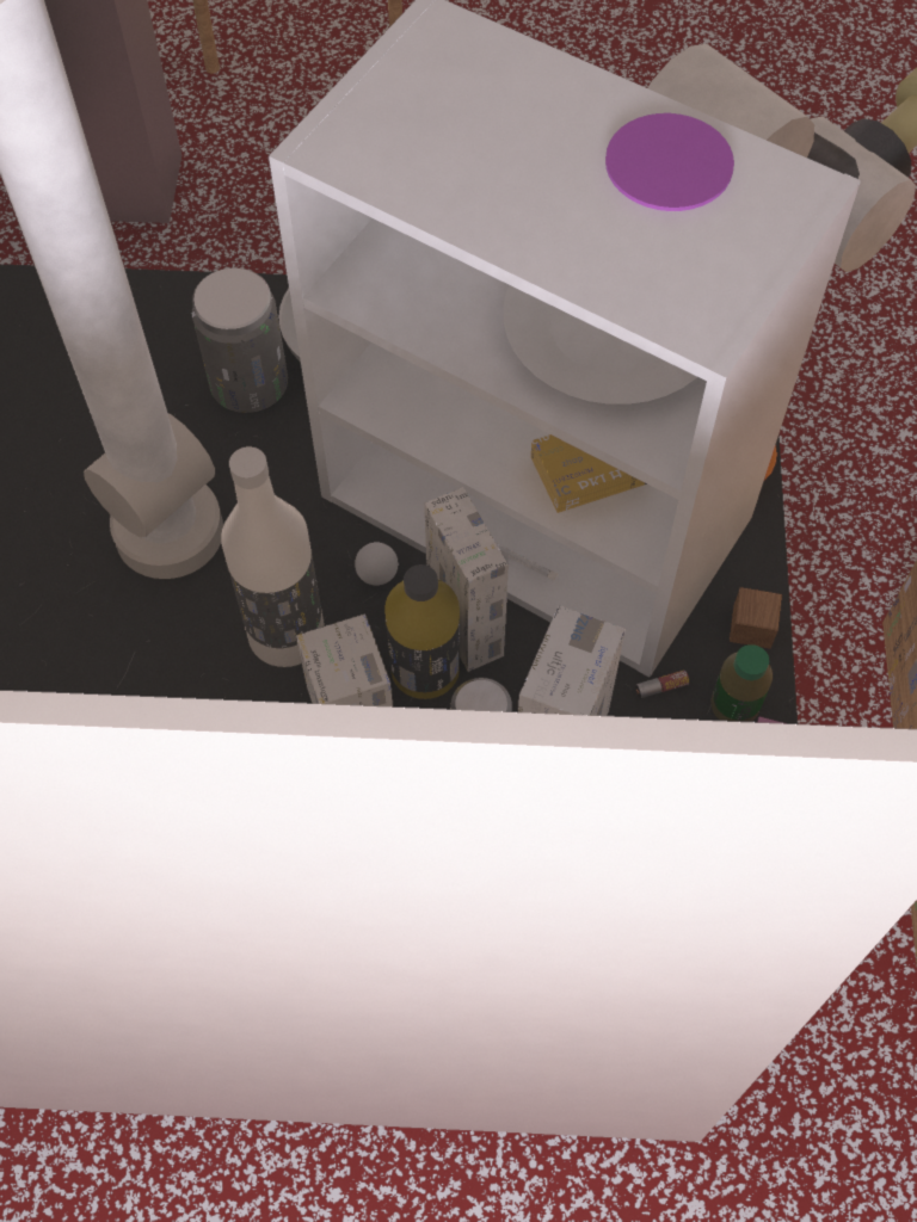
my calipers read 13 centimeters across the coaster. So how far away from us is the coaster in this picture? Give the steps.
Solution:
Physical size = 13.0 cm (given)
Opposite edges: (605, 162), (733, 162)
Size in pixels = 733 - 605 = 128 px
Focal length ≈ 1490 px
Distance = focal length · physical size / size in pixels = 1490 · 13.0 / 128 = 151.3 cm
